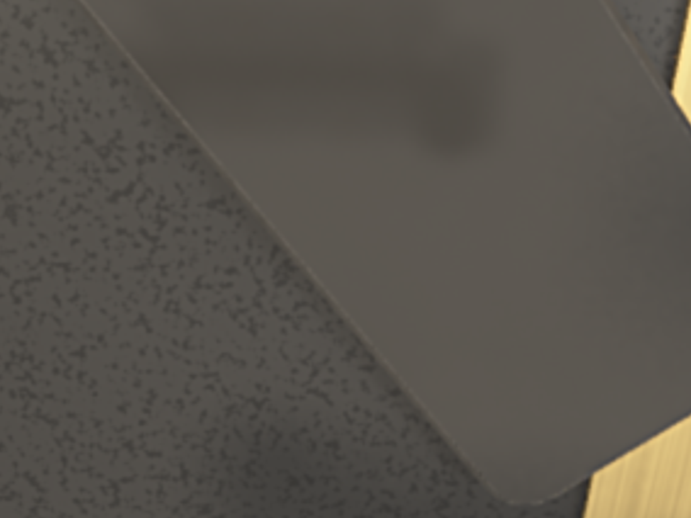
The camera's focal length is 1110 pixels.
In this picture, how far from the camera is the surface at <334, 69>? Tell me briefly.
Its depth is about 8 inches.
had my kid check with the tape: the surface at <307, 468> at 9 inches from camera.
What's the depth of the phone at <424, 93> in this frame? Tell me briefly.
It's 7 inches away.
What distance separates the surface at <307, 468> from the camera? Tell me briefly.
The answer is 9 inches.
